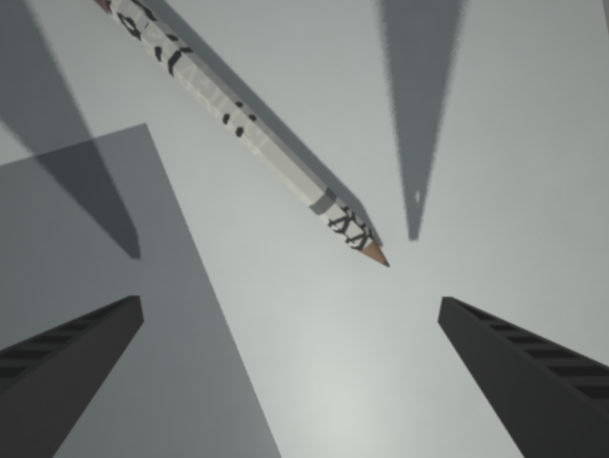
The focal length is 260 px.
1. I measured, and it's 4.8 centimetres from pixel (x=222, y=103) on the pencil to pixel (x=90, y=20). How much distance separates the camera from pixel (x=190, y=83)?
7.3 centimetres
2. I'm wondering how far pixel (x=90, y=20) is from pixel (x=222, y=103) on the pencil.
4.8 centimetres
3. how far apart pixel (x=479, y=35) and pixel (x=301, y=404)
16 centimetres
